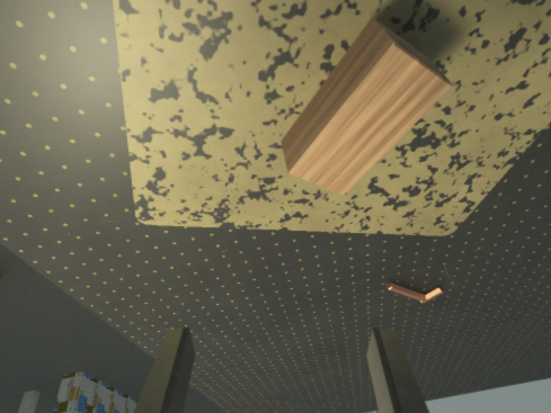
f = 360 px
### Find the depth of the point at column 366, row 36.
The point at column 366, row 36 is at a depth of 7.1 in.

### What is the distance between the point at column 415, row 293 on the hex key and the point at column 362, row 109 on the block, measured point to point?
The Euclidean distance from the point at column 415, row 293 on the hex key to the point at column 362, row 109 on the block measures 11.3 in.

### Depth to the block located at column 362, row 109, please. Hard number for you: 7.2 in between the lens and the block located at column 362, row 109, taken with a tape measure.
The block located at column 362, row 109 is at a depth of 7.2 in.

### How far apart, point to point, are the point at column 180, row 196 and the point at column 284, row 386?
A straight line from the point at column 180, row 196 to the point at column 284, row 386 would be 19 in long.

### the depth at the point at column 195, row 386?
The point at column 195, row 386 sits 21.9 in from the camera.

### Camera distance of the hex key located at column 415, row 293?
In camera coordinates, the hex key located at column 415, row 293 has a depth of 15.9 in.

